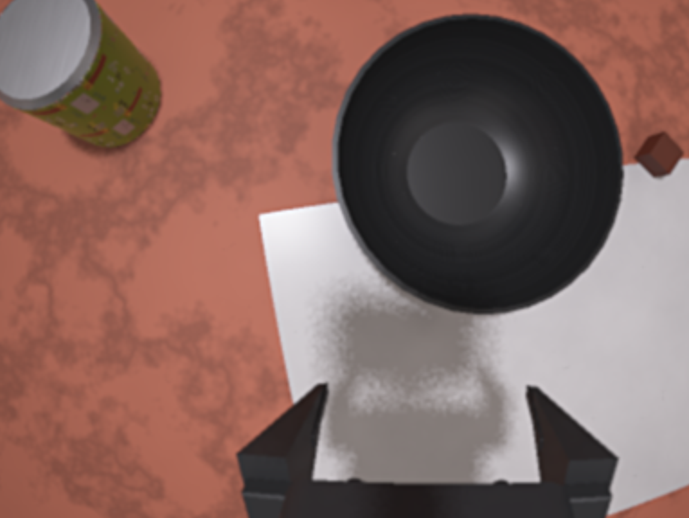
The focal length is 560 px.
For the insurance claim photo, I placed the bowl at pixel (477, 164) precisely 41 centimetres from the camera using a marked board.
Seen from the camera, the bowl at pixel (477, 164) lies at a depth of 41 centimetres.
